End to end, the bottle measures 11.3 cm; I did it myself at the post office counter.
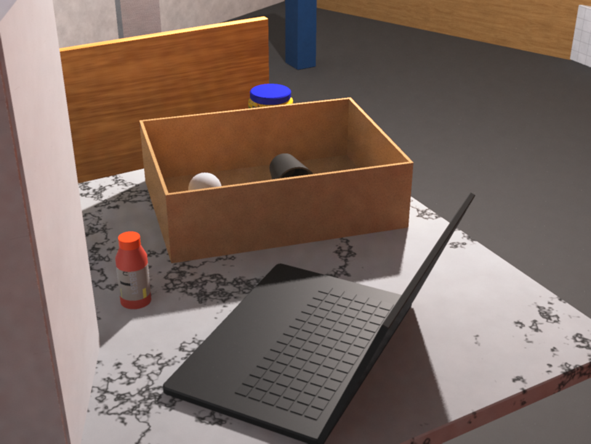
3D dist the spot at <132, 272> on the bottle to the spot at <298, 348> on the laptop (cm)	26.1
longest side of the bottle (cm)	11.3
